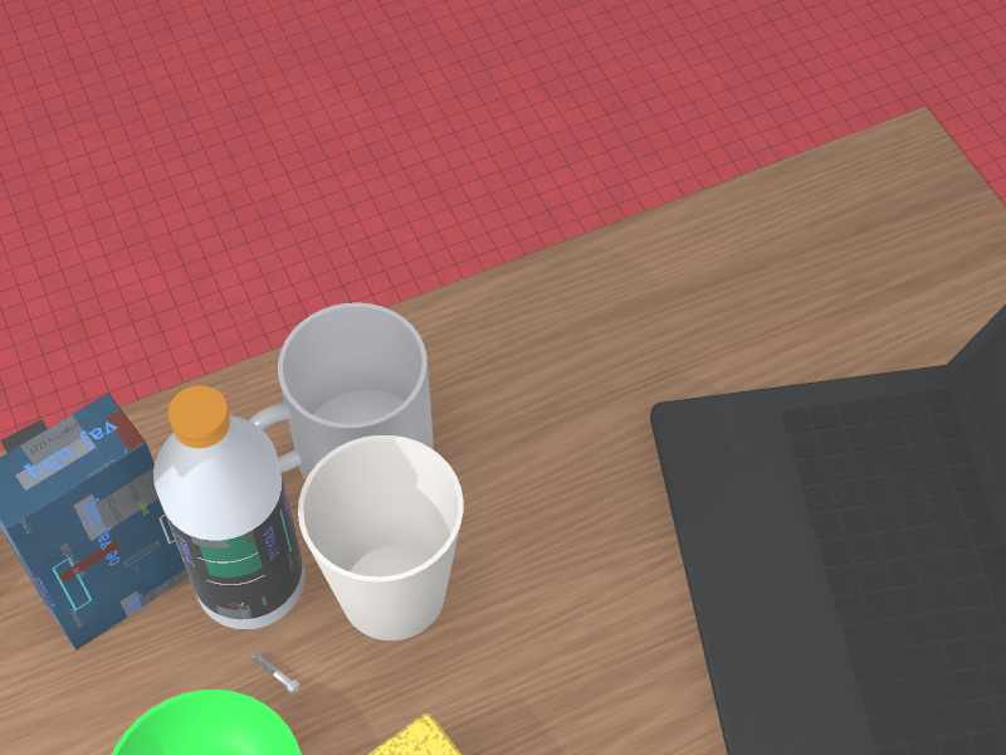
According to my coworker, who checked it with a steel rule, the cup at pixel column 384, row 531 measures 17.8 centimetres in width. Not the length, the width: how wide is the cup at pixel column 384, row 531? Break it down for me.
Real size ≈ 17.8 cm (from the question)
So the width is 17.8 cm.
